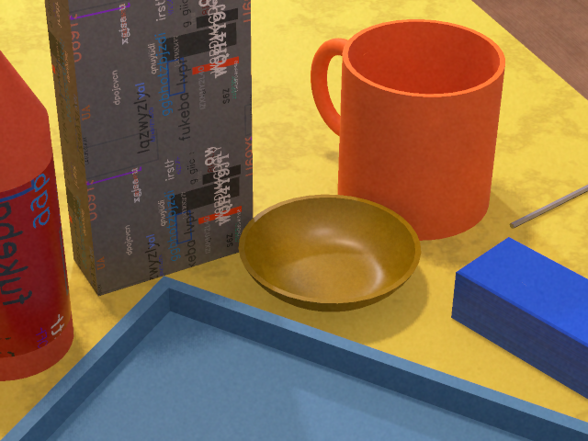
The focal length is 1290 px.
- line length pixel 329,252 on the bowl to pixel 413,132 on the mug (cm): 8
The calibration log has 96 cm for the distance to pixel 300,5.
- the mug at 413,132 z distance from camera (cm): 68
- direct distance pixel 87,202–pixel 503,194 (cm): 25
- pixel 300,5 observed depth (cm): 96
